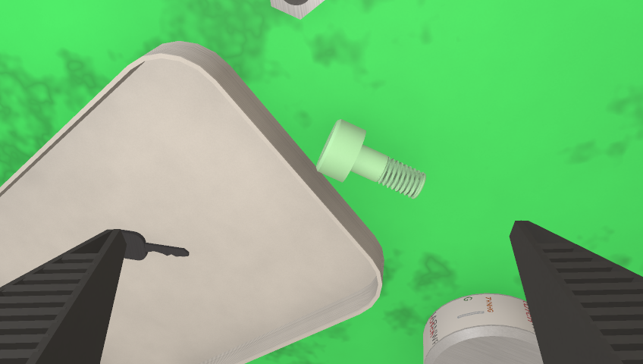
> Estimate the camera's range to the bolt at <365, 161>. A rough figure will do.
25 cm
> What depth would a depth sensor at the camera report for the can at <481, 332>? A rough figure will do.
28 cm
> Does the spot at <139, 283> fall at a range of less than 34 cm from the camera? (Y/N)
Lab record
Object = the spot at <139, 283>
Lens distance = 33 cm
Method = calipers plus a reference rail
Y
